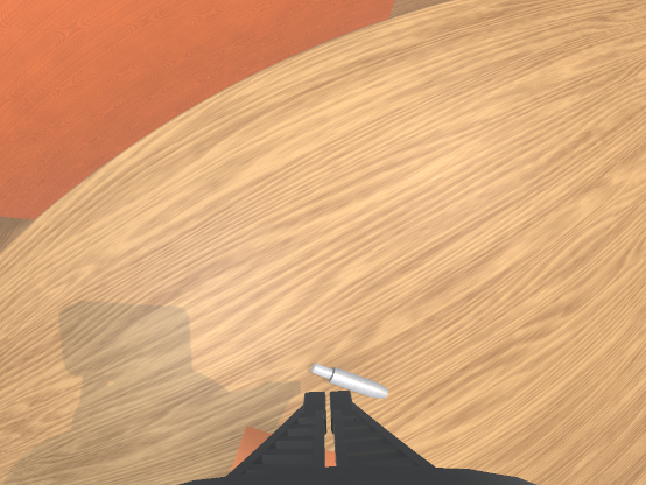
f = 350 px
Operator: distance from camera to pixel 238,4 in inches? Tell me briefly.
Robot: Around 20.1 in.
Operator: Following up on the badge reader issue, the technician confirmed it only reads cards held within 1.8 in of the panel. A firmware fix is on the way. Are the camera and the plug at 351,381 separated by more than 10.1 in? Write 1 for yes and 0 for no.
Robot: 0
